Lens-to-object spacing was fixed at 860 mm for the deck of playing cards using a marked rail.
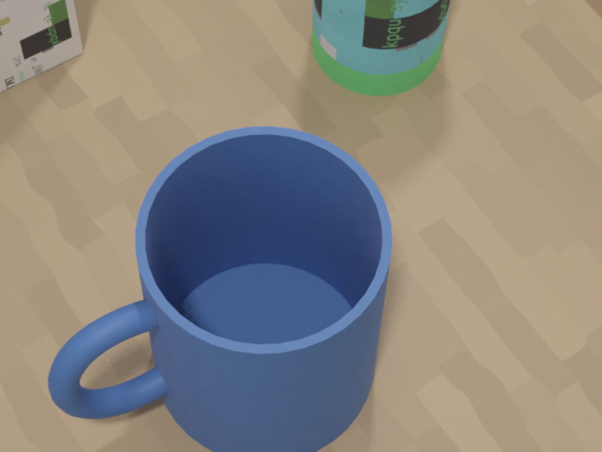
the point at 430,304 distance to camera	570 mm
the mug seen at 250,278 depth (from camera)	570 mm
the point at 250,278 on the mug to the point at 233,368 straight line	101 mm
